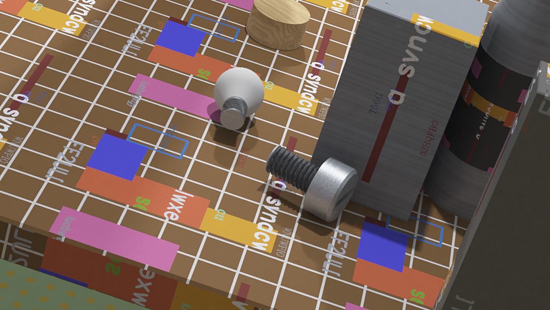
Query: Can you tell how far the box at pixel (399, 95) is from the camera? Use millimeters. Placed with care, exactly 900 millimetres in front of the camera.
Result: 900 millimetres
